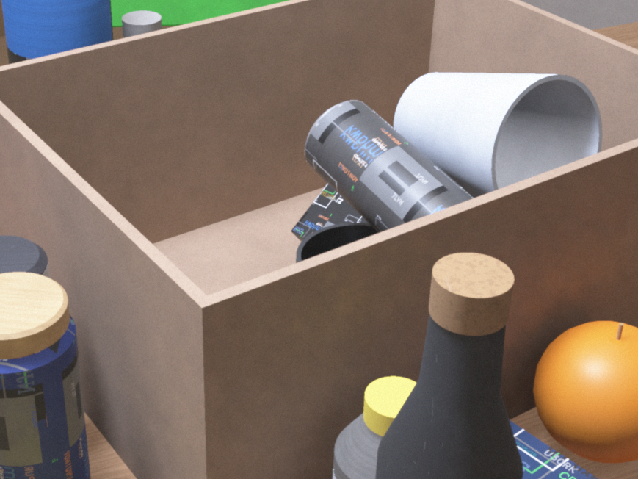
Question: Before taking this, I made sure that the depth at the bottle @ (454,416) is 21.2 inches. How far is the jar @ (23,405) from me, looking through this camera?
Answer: 26.2 inches

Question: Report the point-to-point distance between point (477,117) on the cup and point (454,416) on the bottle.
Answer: 13.1 inches

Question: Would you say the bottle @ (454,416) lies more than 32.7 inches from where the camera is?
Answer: no

